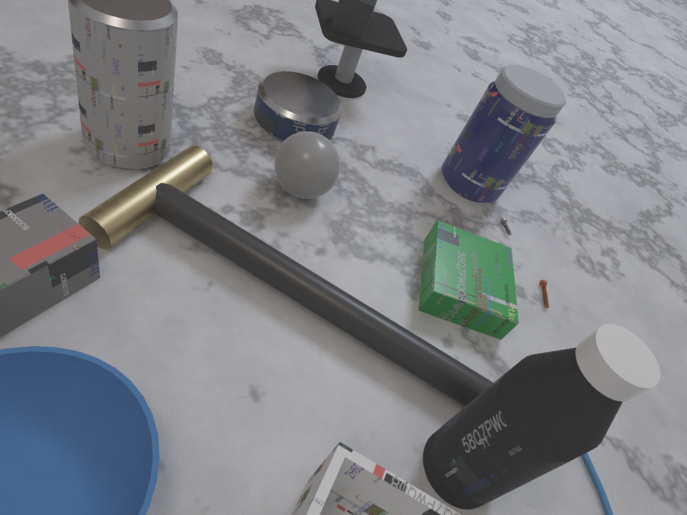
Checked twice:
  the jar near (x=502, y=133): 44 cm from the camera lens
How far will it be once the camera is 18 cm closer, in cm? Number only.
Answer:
26
